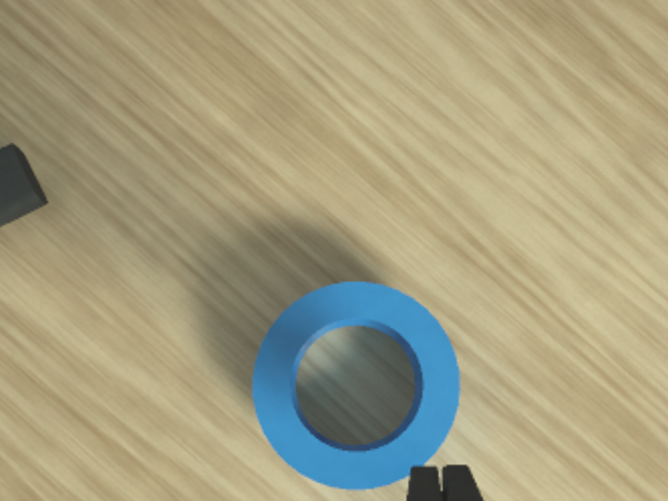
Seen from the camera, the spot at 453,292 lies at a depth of 0.18 metres.
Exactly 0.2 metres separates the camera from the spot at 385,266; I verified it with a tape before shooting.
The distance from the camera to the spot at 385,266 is 0.2 metres.
